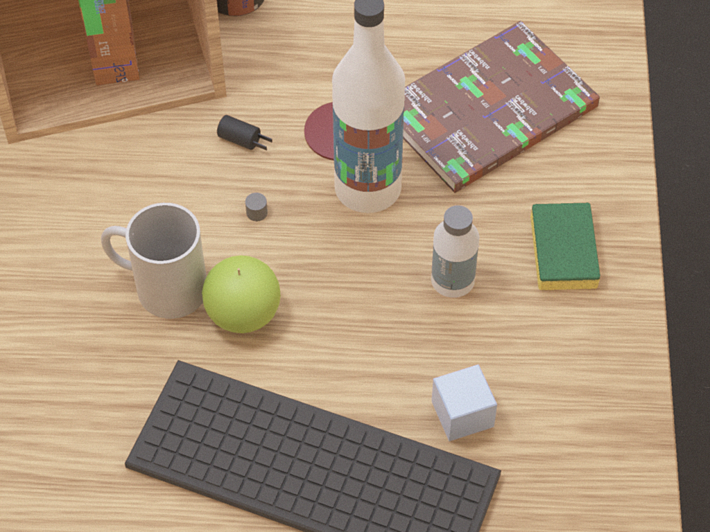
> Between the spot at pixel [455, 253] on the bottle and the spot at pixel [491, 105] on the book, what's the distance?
0.26 m
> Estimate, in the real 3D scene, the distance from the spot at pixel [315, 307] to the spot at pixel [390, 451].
0.2 m
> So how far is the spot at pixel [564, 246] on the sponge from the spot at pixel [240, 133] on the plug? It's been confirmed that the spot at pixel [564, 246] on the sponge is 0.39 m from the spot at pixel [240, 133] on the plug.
0.39 m
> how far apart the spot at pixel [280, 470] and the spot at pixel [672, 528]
0.39 m
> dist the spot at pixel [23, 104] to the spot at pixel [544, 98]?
0.61 m
